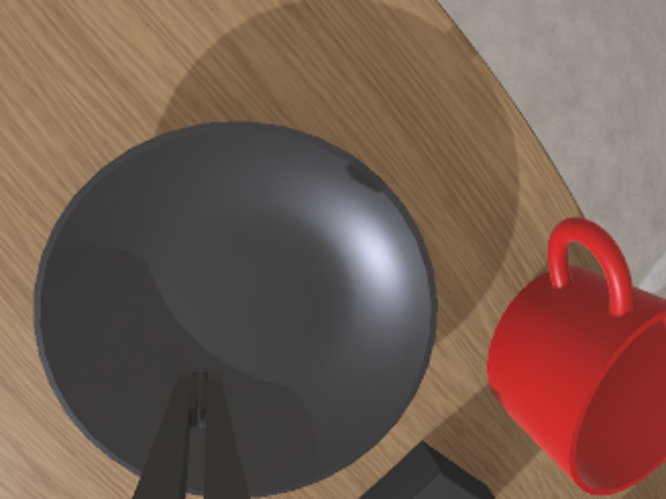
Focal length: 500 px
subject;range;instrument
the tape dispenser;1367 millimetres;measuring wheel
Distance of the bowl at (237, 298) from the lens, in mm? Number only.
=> 209
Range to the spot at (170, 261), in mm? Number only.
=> 200
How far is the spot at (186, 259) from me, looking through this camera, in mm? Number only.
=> 201
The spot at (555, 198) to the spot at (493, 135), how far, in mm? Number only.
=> 47
